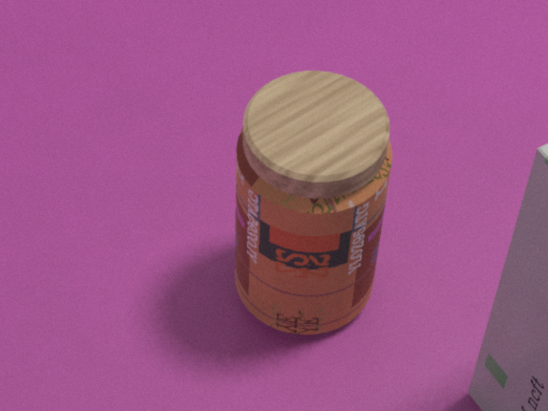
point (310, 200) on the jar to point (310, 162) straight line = 1.8 cm
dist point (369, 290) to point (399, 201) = 7.1 cm
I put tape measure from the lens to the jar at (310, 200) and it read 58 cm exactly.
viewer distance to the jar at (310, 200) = 58 cm
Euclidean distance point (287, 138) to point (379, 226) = 7.1 cm
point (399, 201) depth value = 71.6 cm
